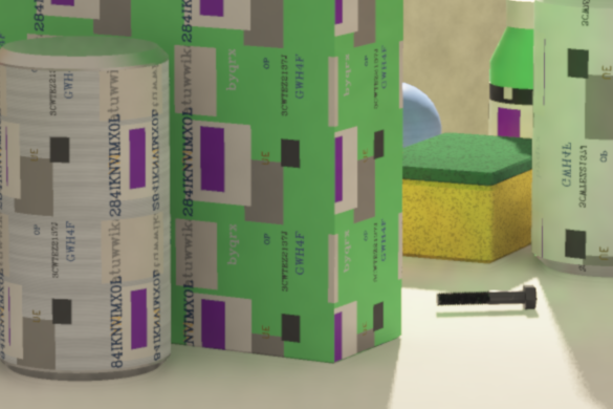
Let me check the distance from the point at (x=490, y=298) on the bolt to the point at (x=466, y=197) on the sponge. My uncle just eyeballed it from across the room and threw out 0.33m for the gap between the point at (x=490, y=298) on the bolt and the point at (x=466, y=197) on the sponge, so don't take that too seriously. It's about 0.1m.
